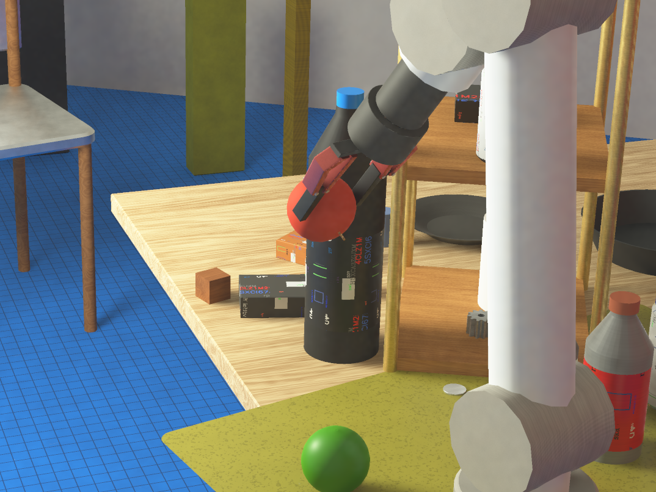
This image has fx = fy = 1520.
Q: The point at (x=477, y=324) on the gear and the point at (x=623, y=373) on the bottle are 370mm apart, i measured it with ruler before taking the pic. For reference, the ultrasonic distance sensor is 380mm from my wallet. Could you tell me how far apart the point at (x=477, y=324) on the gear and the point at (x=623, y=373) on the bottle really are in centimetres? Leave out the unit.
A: 37
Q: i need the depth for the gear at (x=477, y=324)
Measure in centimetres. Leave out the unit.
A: 227
